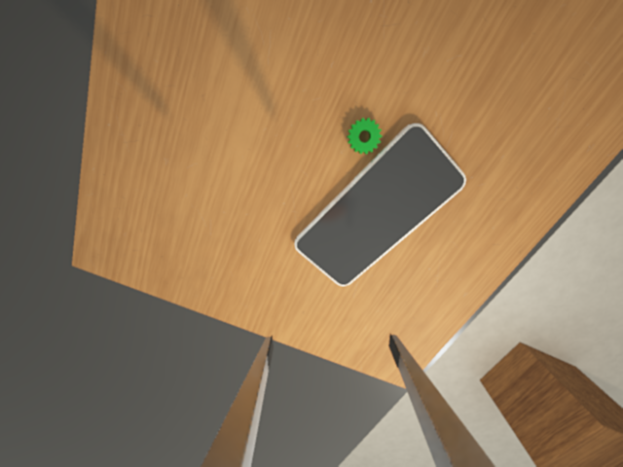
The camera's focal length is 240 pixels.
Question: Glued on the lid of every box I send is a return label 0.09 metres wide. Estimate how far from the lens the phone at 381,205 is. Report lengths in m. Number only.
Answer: 0.22

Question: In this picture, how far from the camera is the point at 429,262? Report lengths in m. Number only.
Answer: 0.25

